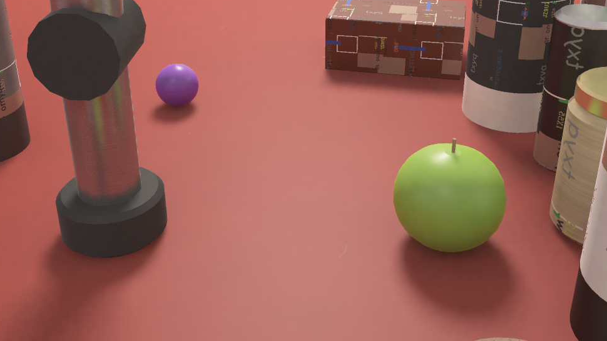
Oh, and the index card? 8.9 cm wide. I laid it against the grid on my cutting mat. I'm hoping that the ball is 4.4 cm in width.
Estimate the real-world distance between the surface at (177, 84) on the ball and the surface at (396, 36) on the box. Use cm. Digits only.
24.3
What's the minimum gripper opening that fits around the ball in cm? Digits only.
4.1
